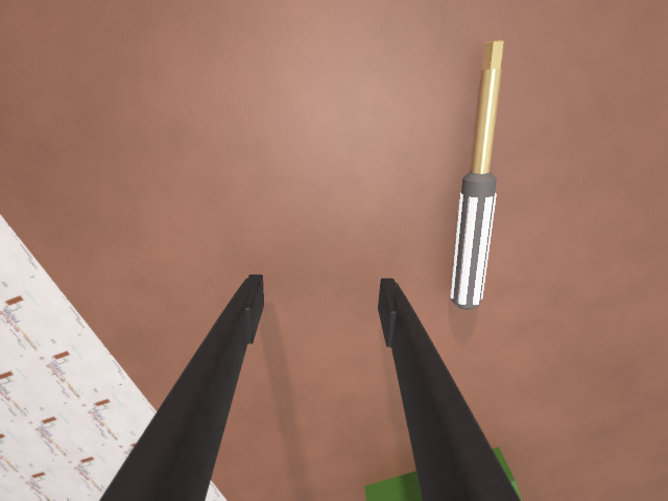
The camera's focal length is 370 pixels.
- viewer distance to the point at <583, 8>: 0.147 m.
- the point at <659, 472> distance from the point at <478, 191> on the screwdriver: 0.272 m.
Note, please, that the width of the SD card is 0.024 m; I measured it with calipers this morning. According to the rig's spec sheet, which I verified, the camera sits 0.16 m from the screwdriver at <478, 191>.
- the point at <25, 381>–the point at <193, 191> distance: 1.535 m.
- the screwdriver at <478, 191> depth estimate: 0.16 m.
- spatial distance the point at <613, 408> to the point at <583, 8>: 0.231 m.
